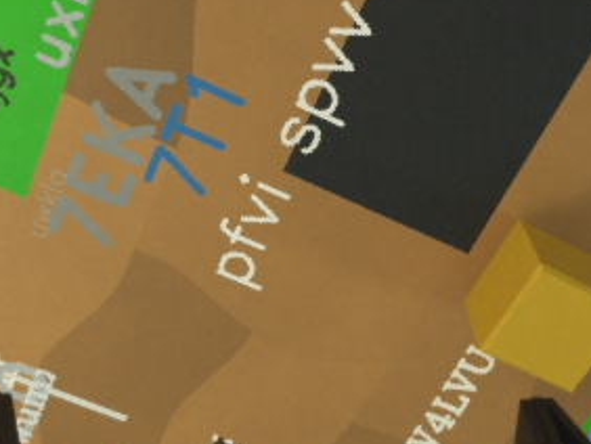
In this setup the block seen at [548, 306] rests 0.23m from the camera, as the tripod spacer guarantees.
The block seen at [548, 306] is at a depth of 0.23m.
